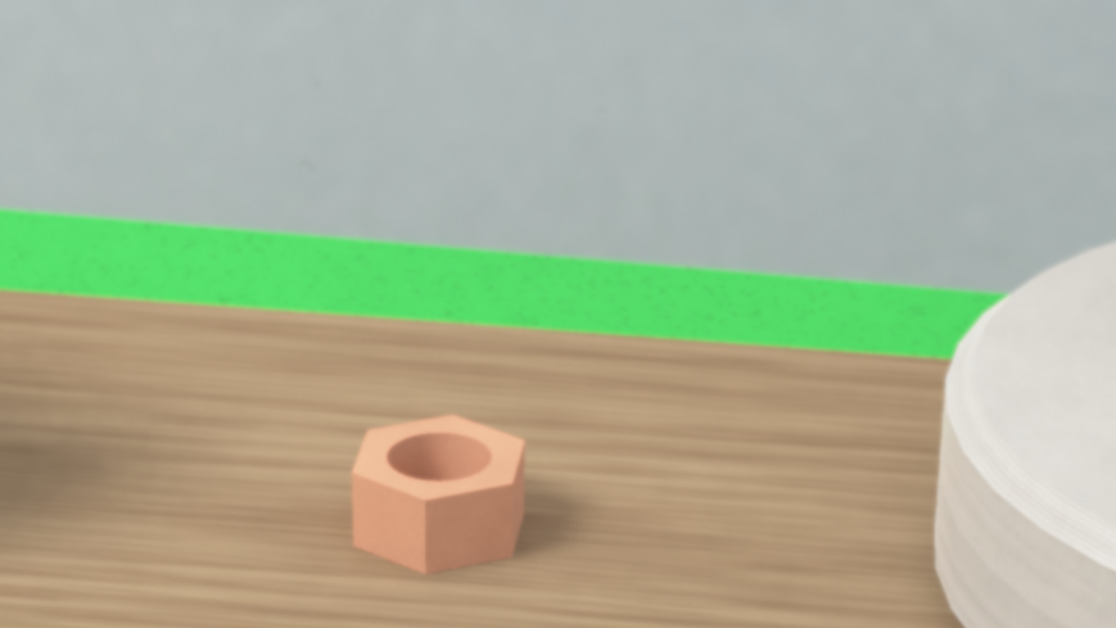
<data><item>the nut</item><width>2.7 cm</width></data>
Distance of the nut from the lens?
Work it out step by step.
Actual size ≈ 2.7 cm (given)
Edge pixels: (353, 494), (523, 494)
Apparent size = 523 − 353 = 170 px
Focal length ≈ 3440 px
Depth = focal length × actual size / apparent size = 3440 × 2.7 / 170 = 54.6 cm
